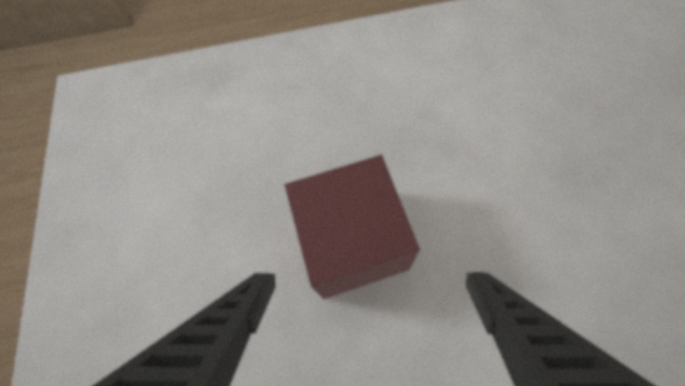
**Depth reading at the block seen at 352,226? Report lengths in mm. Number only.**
181

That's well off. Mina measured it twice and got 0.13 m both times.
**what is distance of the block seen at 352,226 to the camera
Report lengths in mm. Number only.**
130

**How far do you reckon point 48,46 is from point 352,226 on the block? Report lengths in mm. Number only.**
1152

